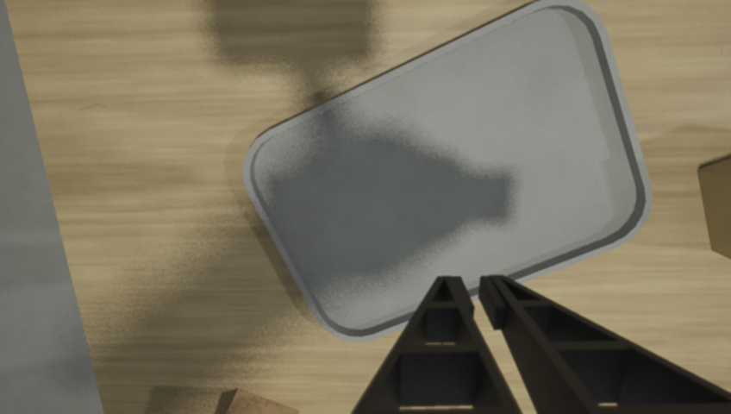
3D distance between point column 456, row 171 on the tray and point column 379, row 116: 45 mm
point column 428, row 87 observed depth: 182 mm
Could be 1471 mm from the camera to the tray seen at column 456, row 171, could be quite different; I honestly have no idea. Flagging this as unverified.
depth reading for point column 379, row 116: 186 mm
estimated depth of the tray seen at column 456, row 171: 191 mm
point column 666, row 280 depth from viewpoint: 205 mm
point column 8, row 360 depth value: 1165 mm
